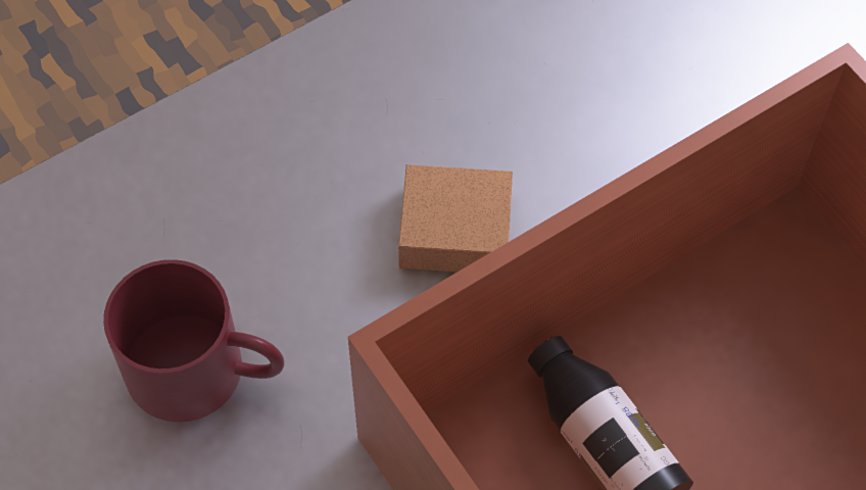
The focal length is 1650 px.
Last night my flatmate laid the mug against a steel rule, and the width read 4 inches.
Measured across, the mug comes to 4 inches.
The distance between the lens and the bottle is 50 inches.
